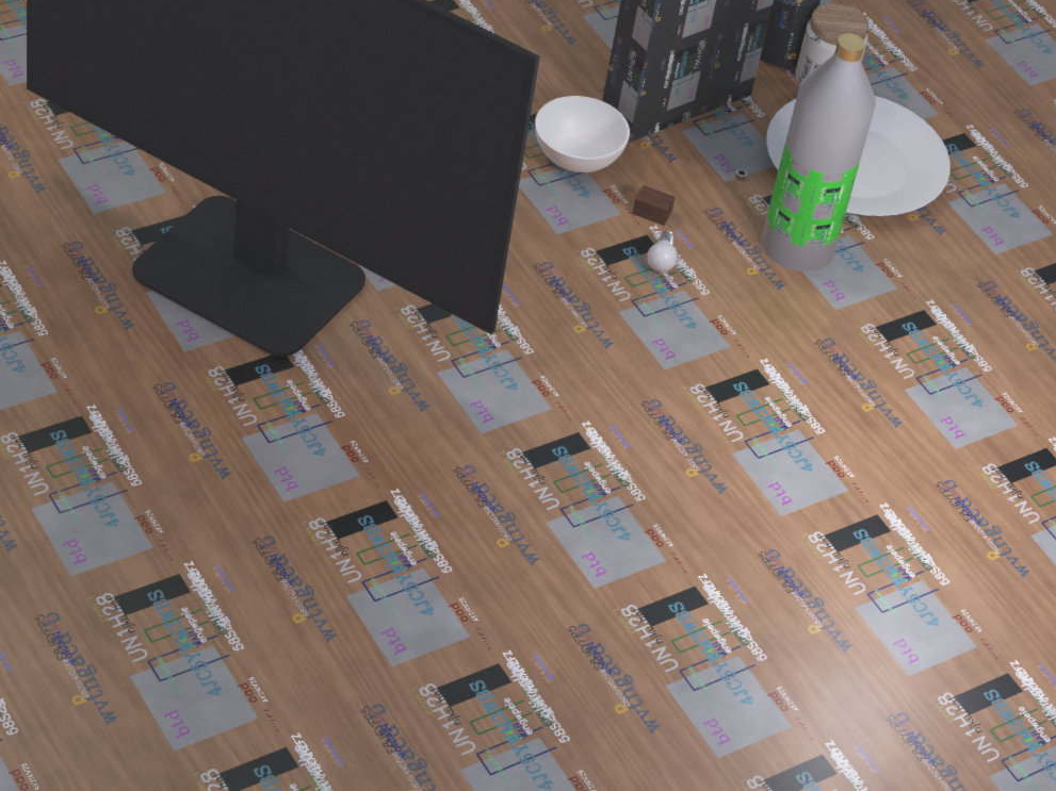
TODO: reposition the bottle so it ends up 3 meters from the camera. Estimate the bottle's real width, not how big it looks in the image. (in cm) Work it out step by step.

Depth ≈ 318.2 cm
Edges: (785, 142), (859, 161)
Apparent span = √((859 - 785)² + (161 - 142)²) = 76 px
Focal length ≈ 2820 px
True span = depth × apparent span / focal length = 318.2 × 76 / 2820 = 8.6 cm
